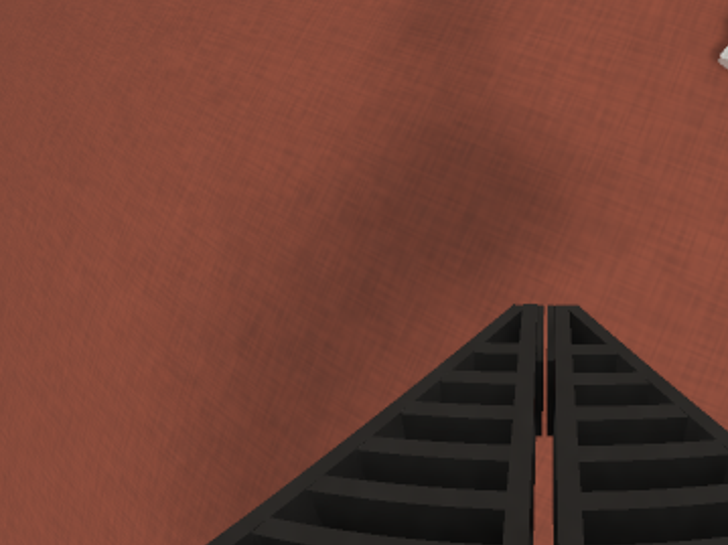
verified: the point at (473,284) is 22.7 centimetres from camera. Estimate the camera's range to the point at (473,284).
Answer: 22.7 centimetres
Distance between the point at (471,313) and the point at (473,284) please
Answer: 1.2 centimetres
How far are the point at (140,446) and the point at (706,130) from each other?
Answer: 33.8 centimetres
